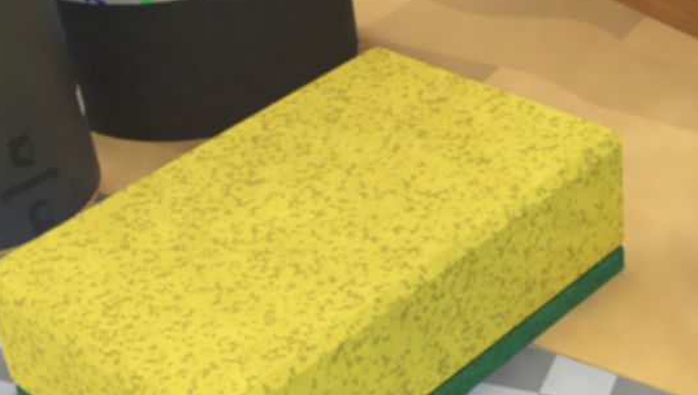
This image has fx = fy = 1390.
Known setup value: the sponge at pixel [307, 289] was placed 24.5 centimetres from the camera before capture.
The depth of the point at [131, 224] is 27 centimetres.
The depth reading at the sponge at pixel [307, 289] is 24.5 centimetres.
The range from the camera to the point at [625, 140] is 33.6 centimetres.
